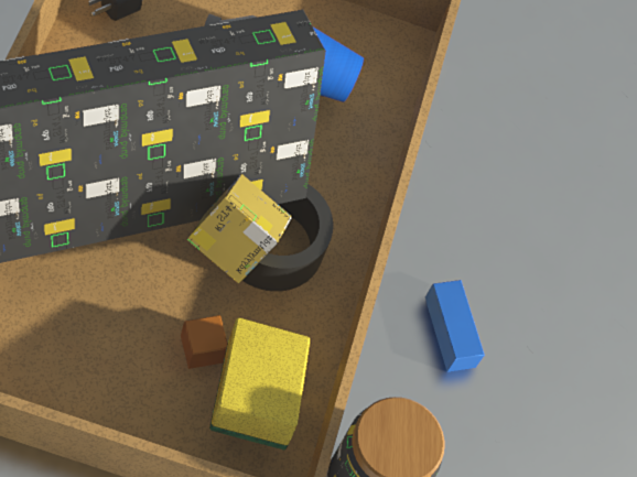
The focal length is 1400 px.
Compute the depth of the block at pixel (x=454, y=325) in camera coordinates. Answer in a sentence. Seen from the camera, the block at pixel (x=454, y=325) lies at a depth of 1330 mm.
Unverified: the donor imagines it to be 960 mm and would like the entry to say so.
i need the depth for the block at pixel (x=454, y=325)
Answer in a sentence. The range from the camera to the block at pixel (x=454, y=325) is 1330 mm.
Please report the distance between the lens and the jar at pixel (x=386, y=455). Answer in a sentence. The camera depth at the jar at pixel (x=386, y=455) is 1135 mm.
